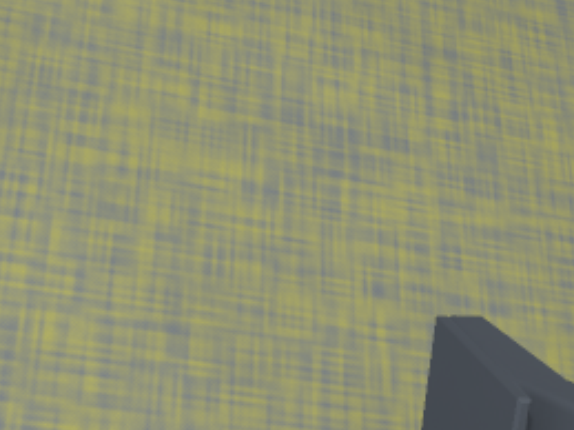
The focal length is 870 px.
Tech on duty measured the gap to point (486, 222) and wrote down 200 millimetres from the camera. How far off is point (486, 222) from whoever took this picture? The answer is 200 millimetres.
